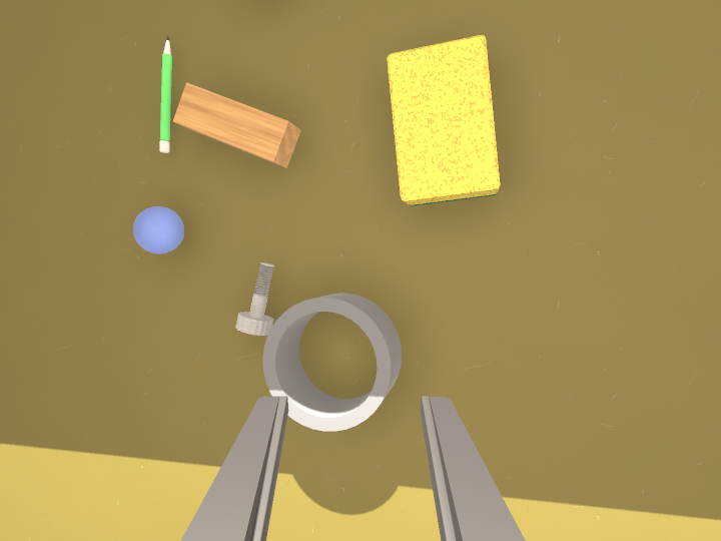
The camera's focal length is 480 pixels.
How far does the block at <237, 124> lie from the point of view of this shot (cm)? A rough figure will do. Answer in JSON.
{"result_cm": 38}

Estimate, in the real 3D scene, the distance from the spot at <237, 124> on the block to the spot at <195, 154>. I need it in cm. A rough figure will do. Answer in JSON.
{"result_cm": 6}

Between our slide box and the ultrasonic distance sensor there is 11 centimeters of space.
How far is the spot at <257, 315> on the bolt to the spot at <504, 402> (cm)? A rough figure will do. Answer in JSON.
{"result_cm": 20}

